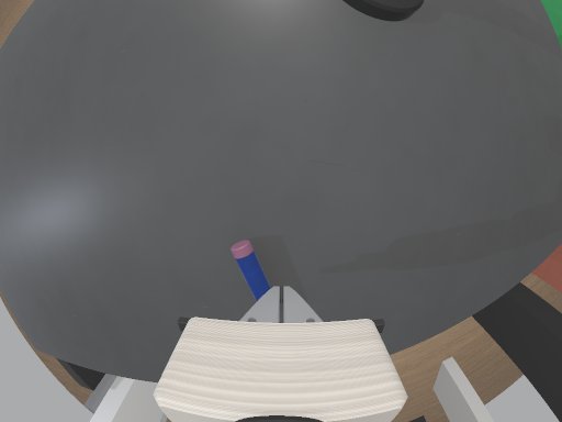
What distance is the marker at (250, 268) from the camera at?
17.3 centimeters.
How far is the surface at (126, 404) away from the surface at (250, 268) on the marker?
147.7 centimeters.
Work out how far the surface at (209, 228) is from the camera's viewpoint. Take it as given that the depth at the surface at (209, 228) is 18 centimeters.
18 centimeters.
